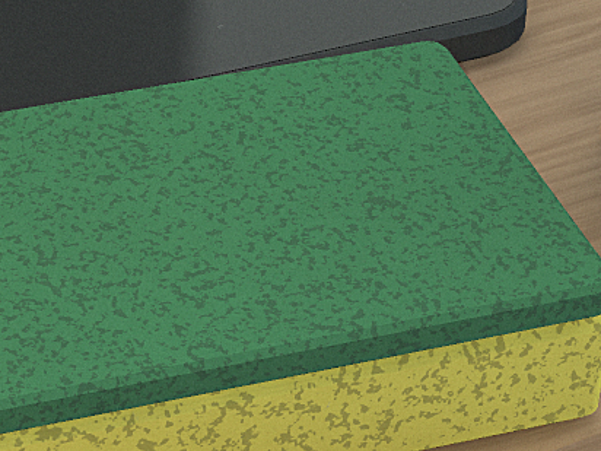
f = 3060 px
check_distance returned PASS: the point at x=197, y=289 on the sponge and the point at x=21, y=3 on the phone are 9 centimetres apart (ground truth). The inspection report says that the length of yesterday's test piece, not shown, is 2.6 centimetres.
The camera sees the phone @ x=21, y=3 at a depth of 43.7 centimetres.
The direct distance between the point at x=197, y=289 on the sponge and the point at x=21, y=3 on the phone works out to 9 centimetres.
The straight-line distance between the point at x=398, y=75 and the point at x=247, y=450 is 6.4 centimetres.
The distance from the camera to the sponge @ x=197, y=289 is 36.1 centimetres.
